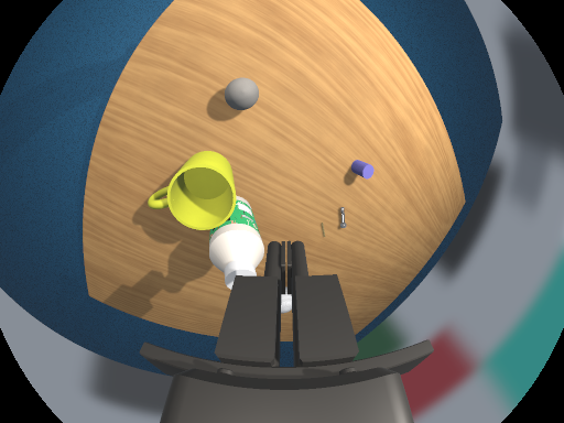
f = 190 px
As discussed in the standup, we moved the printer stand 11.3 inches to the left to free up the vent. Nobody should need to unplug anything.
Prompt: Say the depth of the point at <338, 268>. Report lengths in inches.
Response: 16 inches.

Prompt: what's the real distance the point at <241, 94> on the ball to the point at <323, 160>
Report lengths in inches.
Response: 6.1 inches.

